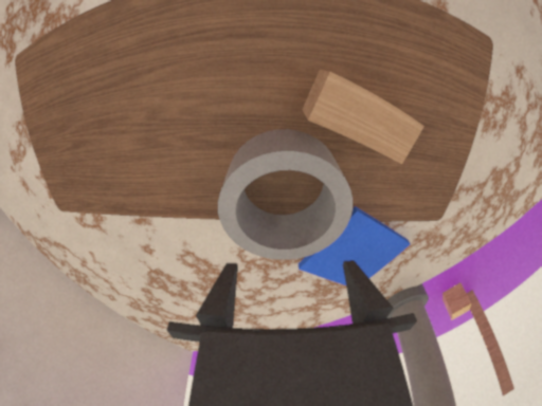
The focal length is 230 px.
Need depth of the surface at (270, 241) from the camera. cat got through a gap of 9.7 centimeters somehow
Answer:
Close to 19.9 centimeters.
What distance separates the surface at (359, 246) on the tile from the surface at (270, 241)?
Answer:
Estimated: 11.5 centimeters.
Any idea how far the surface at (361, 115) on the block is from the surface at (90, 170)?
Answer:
Close to 27.2 centimeters.
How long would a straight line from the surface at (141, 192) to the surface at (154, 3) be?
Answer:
~18.5 centimeters
